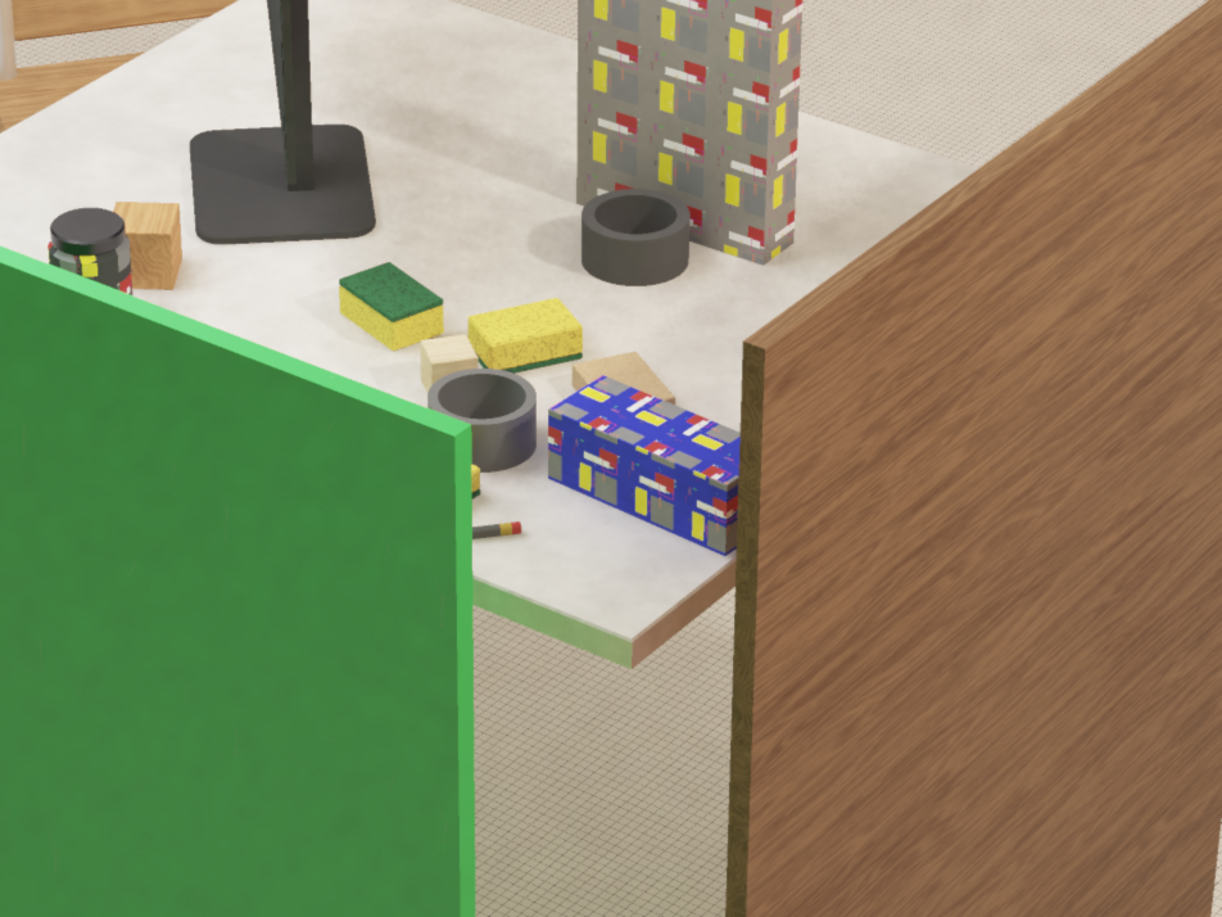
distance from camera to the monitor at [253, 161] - 4.11 metres.
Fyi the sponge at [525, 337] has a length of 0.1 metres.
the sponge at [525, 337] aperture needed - 0.06 metres.
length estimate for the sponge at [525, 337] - 0.1 metres.
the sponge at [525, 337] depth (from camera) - 3.88 metres.
